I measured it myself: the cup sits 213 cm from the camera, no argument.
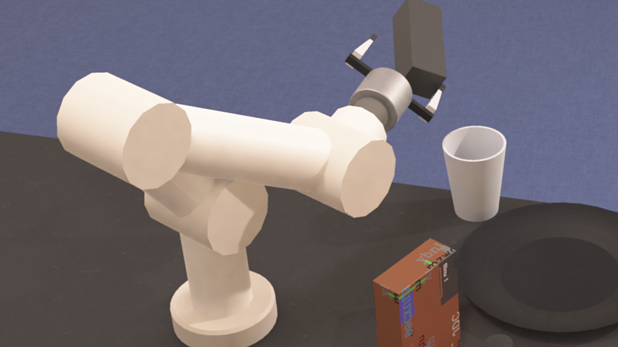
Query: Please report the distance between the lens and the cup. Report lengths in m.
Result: 2.13
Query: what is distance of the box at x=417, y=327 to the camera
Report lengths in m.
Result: 1.82
